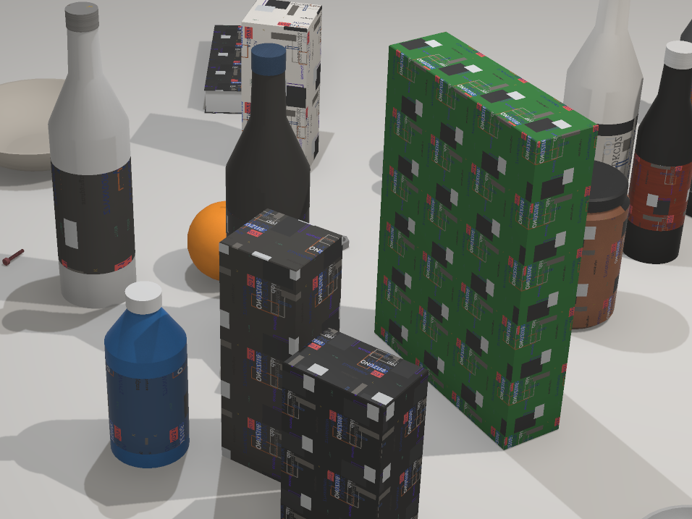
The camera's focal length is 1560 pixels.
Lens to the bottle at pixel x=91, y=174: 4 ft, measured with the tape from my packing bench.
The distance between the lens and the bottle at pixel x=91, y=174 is 4 ft.
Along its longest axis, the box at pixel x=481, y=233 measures 1 ft.
